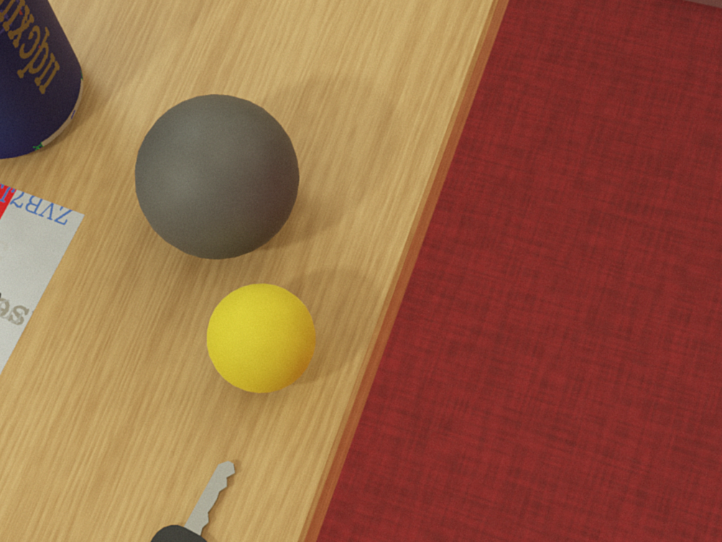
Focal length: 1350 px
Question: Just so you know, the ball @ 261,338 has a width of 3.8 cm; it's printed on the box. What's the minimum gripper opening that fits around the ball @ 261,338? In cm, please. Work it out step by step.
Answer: Real size = 3.8 cm (from the question)
So the width is 3.8 cm.
